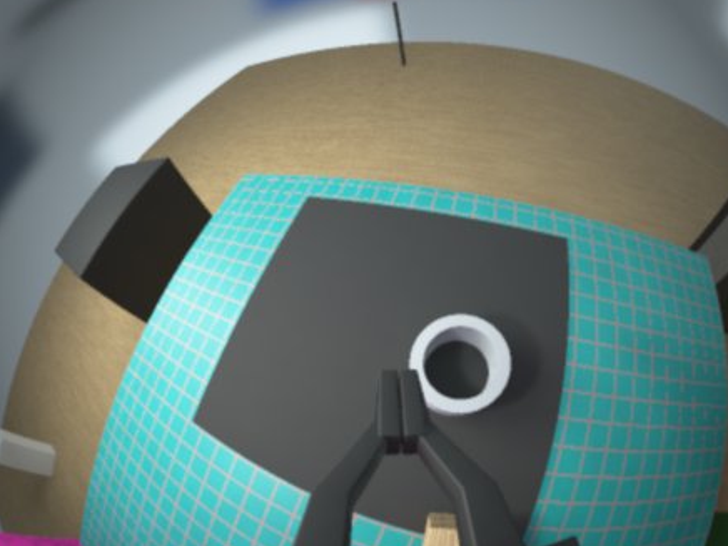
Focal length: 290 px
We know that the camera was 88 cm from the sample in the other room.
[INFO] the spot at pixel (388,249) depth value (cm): 41.2
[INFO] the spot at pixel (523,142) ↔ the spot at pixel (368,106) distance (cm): 135
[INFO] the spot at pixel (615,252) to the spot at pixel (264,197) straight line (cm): 62.4
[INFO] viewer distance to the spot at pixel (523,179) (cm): 150.9
